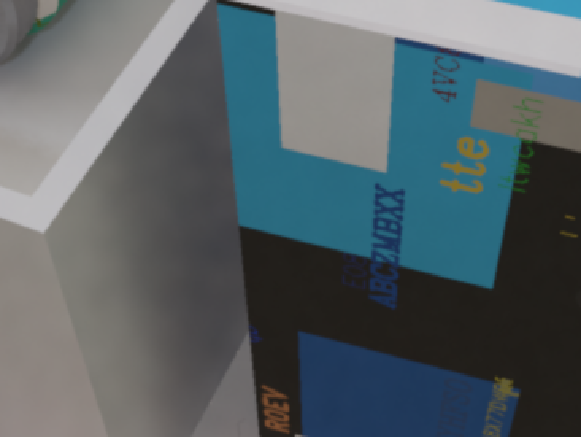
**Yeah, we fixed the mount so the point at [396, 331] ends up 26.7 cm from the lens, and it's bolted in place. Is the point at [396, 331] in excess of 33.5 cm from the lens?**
no

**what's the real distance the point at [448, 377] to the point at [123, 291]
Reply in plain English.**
Straight line: 8.5 cm.

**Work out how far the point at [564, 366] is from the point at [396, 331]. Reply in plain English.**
I get 3.8 cm.

